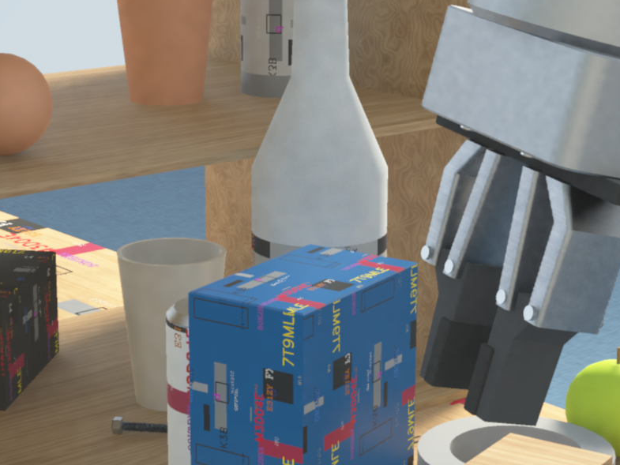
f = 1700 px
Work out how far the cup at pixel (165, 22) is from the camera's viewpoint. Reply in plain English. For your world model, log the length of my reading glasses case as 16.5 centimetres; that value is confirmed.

The distance from the camera to the cup at pixel (165, 22) is 108 centimetres.

